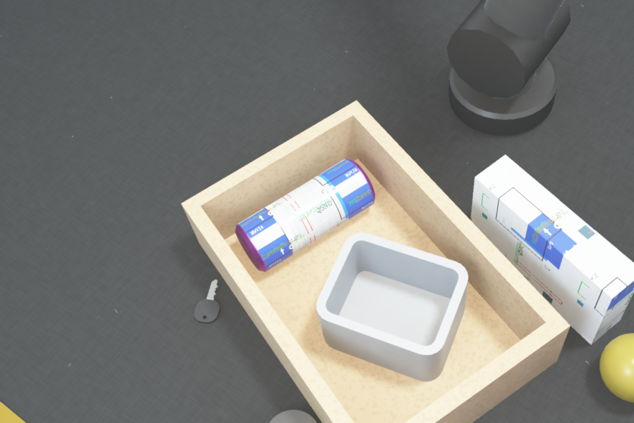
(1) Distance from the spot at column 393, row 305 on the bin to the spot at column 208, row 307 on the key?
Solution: Roughly 0.177 m in a straight line.
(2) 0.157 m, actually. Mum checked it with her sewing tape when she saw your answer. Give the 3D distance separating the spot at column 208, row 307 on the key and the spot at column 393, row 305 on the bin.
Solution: You said it's 0.157 m.
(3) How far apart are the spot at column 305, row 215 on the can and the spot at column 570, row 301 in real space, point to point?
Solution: It comes to 0.222 m.
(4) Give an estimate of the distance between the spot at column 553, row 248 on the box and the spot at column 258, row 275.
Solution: Straight line: 0.249 m.
